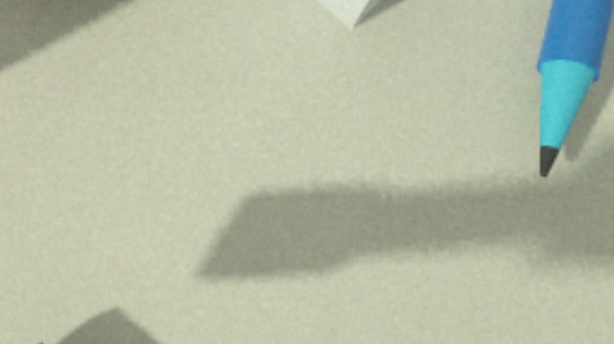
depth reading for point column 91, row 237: 15cm.
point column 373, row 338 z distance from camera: 15cm.
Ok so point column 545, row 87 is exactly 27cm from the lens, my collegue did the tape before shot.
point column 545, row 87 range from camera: 27cm.
